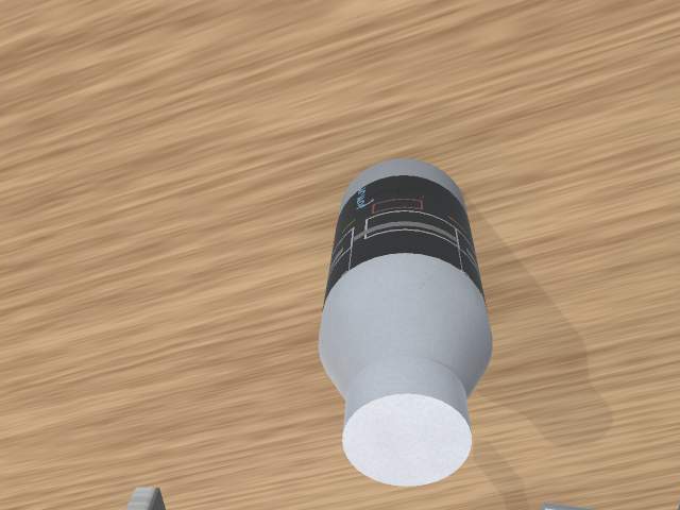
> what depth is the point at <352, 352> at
approximately 16.5 centimetres
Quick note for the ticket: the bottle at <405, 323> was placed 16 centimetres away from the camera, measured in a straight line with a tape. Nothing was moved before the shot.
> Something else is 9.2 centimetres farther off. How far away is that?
25.2 centimetres
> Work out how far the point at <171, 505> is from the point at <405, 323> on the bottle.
approximately 23.3 centimetres
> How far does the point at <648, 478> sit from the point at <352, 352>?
approximately 21.9 centimetres
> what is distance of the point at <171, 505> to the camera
approximately 33.9 centimetres
